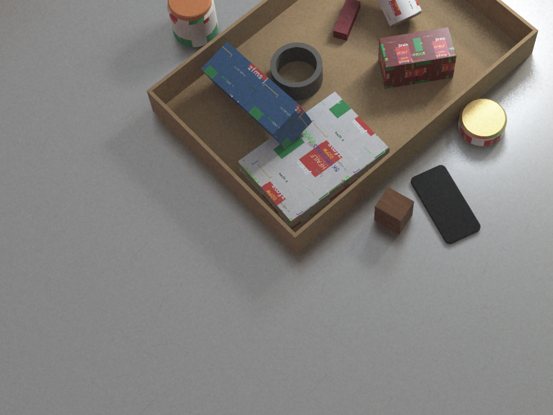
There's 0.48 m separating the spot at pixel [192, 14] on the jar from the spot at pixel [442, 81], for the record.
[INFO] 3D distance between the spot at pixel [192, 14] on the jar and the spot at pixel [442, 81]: 0.48 m
